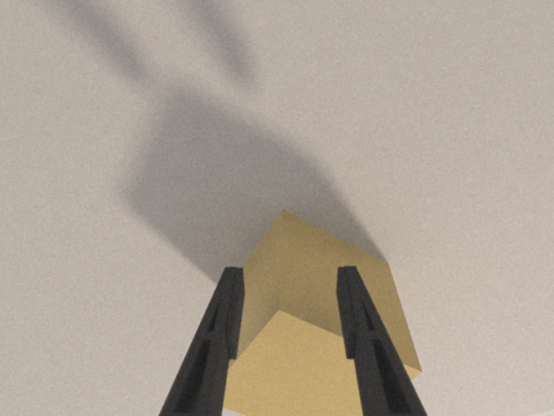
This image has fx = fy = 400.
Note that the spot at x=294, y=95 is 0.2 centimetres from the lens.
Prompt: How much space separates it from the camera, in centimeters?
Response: It looks closer to 14.8 centimetres, so I'd double-check that 0.2 centimetres.

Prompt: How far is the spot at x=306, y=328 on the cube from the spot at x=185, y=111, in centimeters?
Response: around 9.2 centimetres

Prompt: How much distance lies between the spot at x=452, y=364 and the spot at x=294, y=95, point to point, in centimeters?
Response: around 18.3 centimetres

